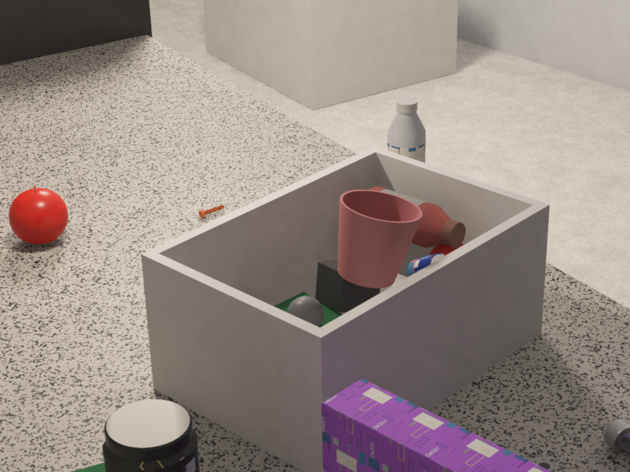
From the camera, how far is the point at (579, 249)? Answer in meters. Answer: Along the camera's viewing axis, the point at (579, 249) is 3.293 m out.
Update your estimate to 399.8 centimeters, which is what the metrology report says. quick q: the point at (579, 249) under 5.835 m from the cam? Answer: yes
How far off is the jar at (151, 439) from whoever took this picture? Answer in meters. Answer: In camera coordinates, the jar at (151, 439) has a depth of 1.388 m.
